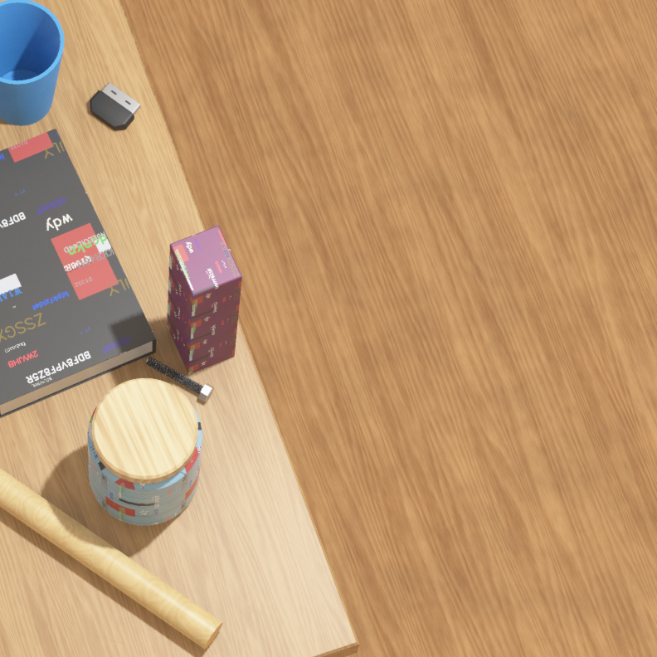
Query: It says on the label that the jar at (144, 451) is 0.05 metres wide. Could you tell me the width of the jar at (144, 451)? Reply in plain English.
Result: The jar at (144, 451) measures 0.05 metres across.
